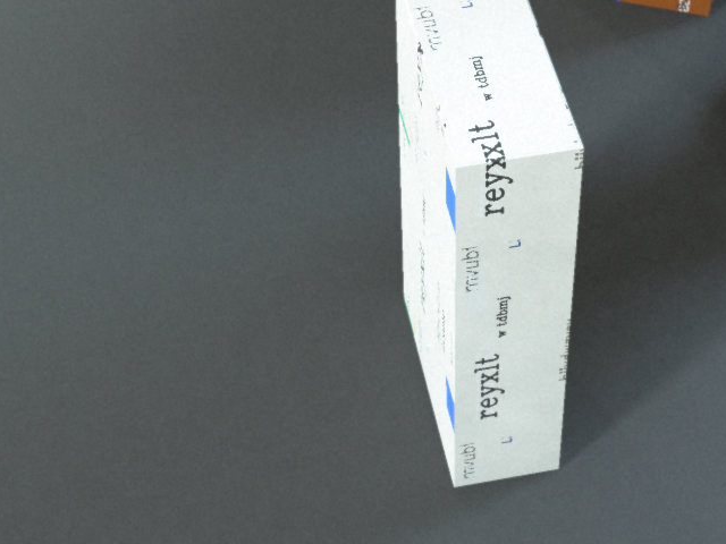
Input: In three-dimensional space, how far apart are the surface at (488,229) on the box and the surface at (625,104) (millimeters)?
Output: Roughly 239 mm in a straight line.
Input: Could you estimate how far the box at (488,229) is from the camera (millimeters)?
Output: It's roughly 543 mm from the lens.
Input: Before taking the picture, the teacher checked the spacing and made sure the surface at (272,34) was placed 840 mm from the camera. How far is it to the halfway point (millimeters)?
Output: That would be 420 mm.
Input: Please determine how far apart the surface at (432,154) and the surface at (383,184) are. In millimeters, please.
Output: I get 186 mm.
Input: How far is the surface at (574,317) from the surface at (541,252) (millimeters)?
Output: Straight line: 145 mm.
